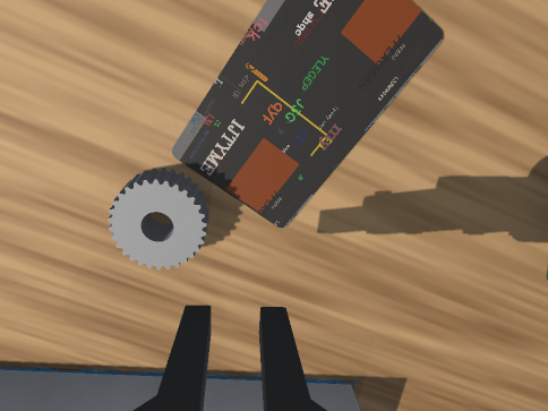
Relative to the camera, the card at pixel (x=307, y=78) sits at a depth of 13.4 centimetres.
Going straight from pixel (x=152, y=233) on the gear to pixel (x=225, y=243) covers 3.1 centimetres.
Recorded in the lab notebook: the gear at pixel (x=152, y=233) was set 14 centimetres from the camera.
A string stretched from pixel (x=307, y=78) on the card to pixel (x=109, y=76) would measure 6.9 centimetres.
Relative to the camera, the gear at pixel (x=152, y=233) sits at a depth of 14 centimetres.
